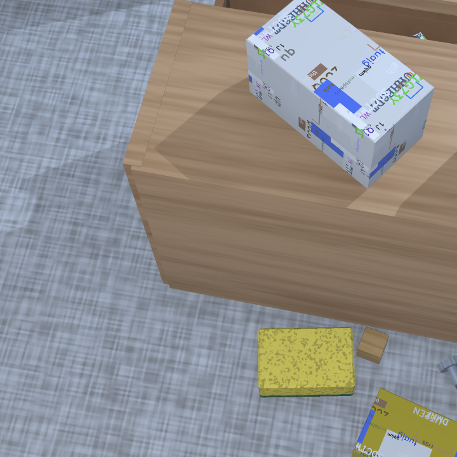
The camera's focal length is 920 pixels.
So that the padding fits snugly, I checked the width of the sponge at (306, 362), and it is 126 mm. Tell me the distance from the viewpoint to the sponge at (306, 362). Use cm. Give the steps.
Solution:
Real span ≈ 12.6 cm (your figure)
Edges: (258, 363), (354, 361)
Span in the image = √((354 - 258)² + (363 - 361)²) = 96 px
Depth = focal length · real span / span in the image = 920 · 12.6 / 96 = 120.8 cm
